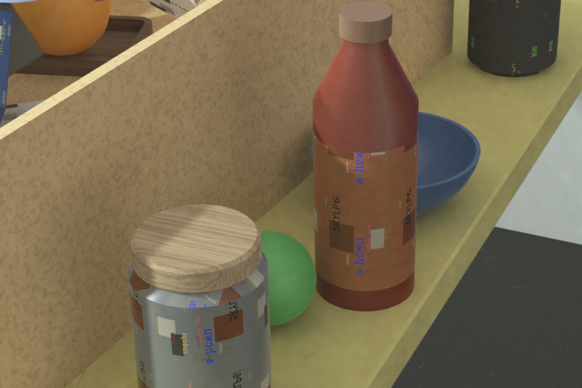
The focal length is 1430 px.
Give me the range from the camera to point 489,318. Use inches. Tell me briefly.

Around 93.4 inches.

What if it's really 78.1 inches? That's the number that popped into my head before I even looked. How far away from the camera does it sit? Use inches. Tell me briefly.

Somewhere near 93.4 inches.

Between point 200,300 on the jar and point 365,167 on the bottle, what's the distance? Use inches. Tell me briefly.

It's about 6.3 inches.

